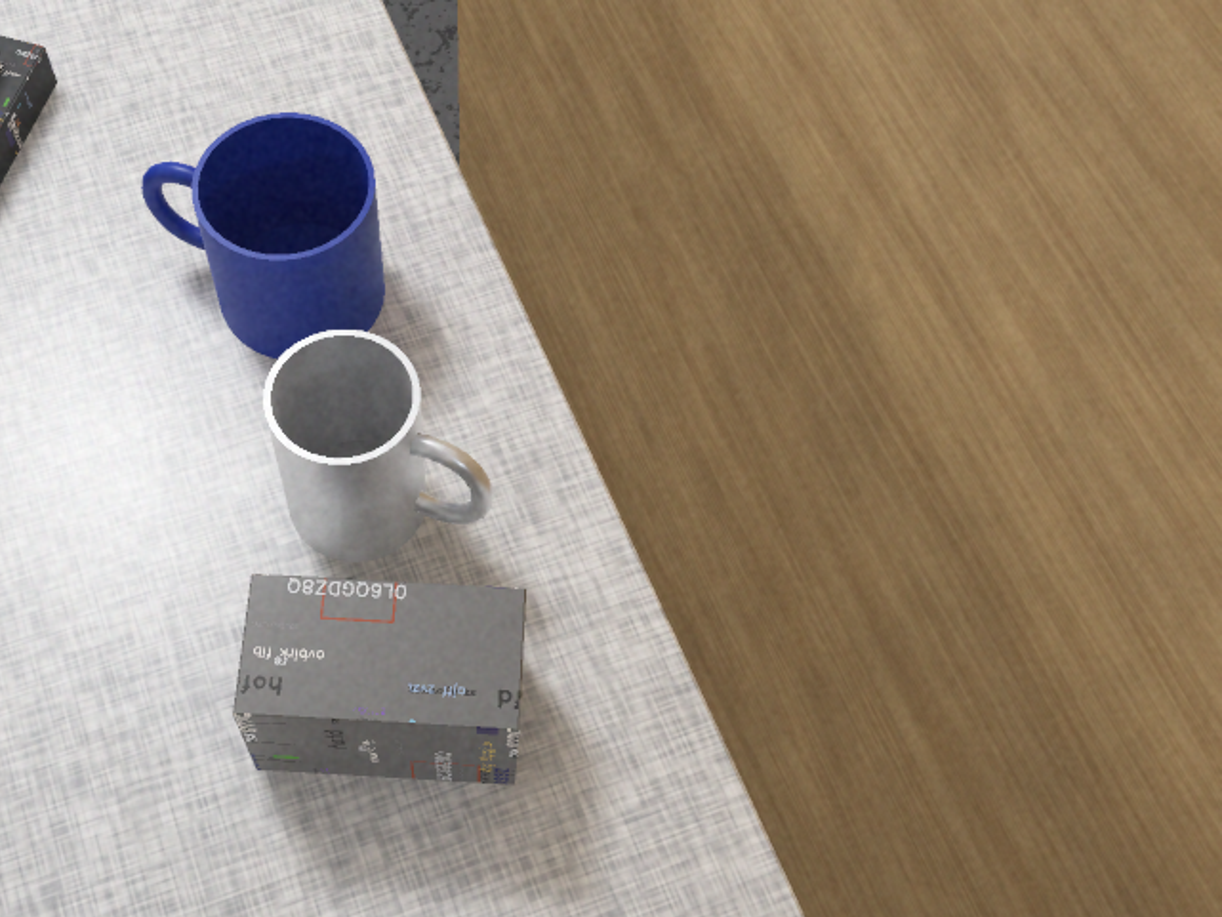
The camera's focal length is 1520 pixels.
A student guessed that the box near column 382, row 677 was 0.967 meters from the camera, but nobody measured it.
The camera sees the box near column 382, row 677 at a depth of 0.615 meters.
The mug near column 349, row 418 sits 0.723 meters from the camera.
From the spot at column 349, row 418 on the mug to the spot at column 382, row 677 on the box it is 0.16 meters.
